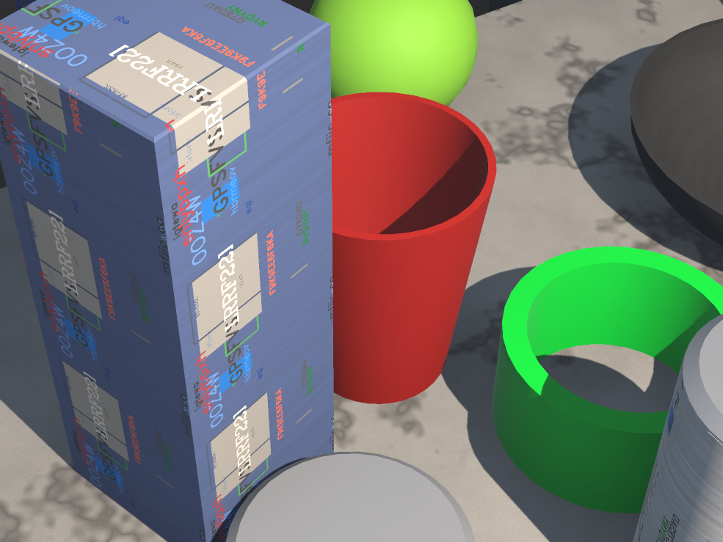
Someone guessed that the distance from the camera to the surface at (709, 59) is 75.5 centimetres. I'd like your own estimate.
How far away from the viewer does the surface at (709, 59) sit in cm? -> 64 centimeters
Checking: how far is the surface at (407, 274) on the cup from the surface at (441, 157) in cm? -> 6.7 centimeters
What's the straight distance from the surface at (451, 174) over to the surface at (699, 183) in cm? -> 16.5 centimeters
